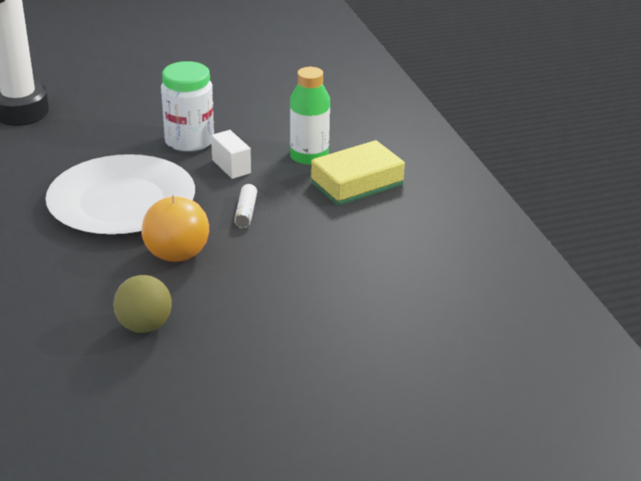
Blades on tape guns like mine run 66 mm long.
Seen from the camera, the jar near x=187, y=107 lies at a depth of 1347 mm.
